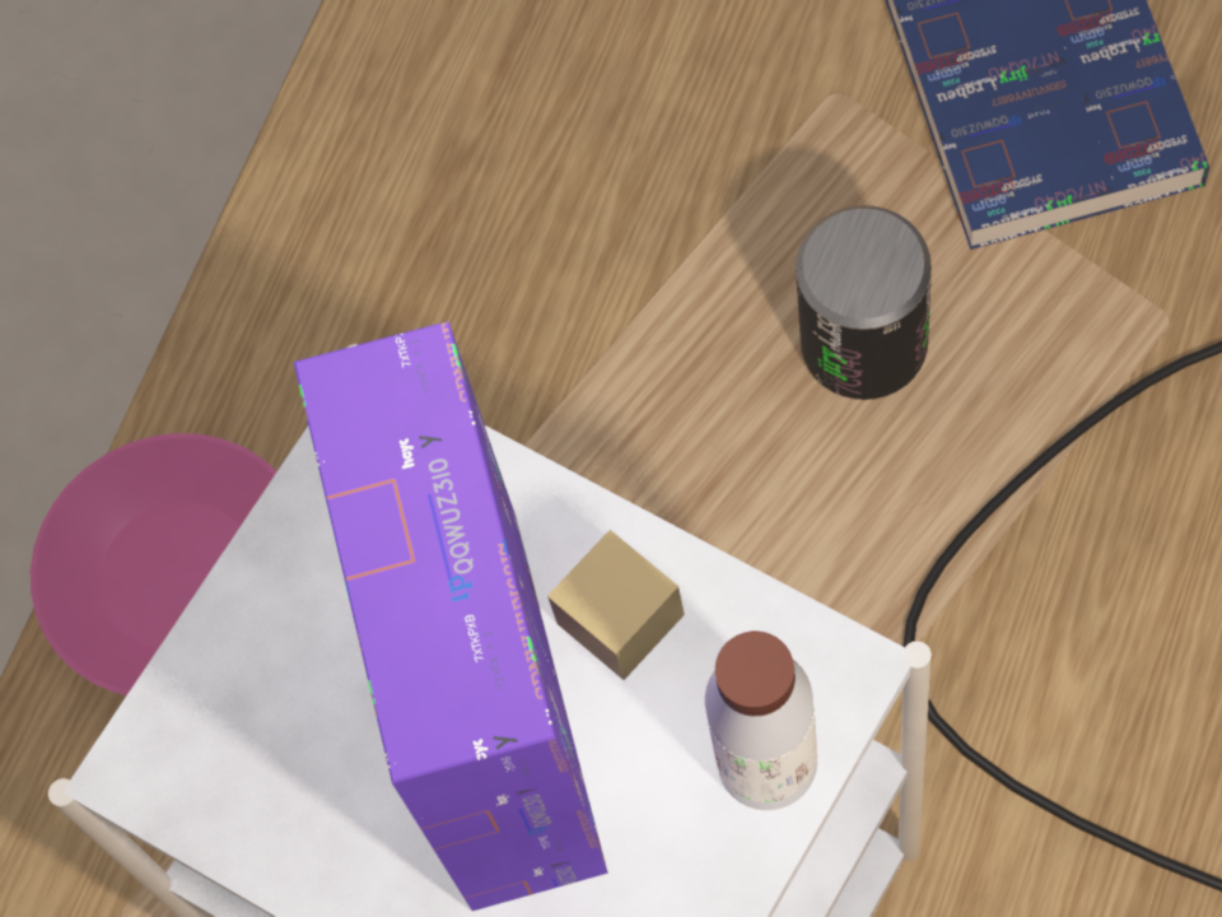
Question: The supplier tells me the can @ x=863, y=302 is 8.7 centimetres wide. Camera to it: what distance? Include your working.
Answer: Actual size = 8.7 cm (given)
Edge pixels: (798, 302), (929, 302)
Apparent size = 929 - 798 = 131 px
Focal length ~ 2840 px
Depth = focal length * actual size / apparent size = 2840 * 8.7 / 131 = 188.6 cm
